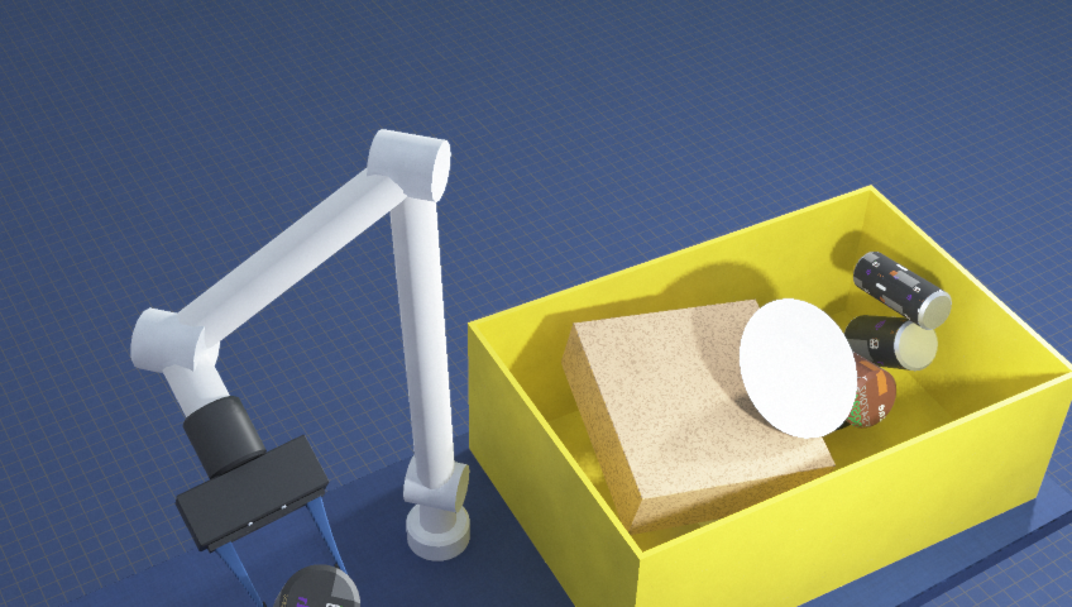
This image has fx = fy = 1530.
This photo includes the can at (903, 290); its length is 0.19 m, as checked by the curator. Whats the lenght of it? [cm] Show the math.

True span ≈ 19.0 cm, as given
There's nothing to calculate: the length is 19.0 cm.
